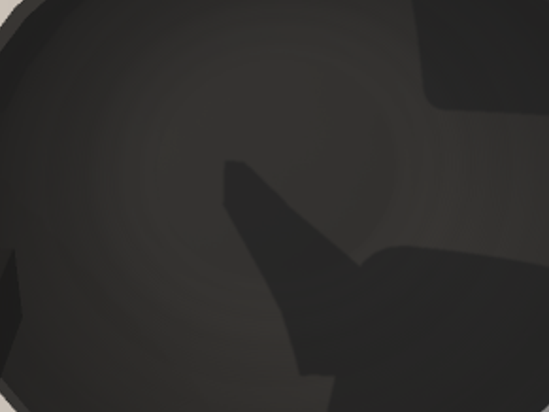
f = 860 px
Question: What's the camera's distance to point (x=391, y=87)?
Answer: approximately 22.9 cm

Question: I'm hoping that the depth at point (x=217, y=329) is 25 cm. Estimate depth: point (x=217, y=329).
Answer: approximately 25.5 cm

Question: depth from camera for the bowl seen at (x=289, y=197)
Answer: approximately 24.2 cm

